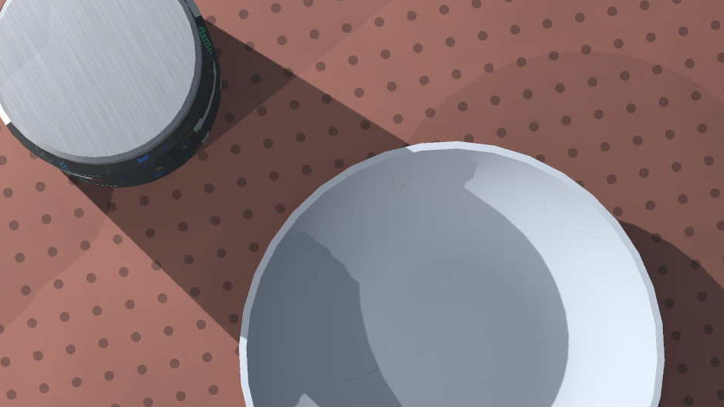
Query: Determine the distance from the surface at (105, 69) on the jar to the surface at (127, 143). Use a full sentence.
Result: Measured in 3D, the distance from the surface at (105, 69) on the jar to the surface at (127, 143) is 2.9 centimetres.
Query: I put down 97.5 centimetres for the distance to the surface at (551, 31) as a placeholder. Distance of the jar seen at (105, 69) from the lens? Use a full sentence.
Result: The distance between the lens and the jar seen at (105, 69) is 92.6 centimetres.
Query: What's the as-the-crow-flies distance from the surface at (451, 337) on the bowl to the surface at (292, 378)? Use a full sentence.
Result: Measured in 3D, the distance from the surface at (451, 337) on the bowl to the surface at (292, 378) is 7 centimetres.
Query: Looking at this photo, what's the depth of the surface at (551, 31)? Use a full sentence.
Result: The surface at (551, 31) has a depth from the camera of 105.1 centimetres.
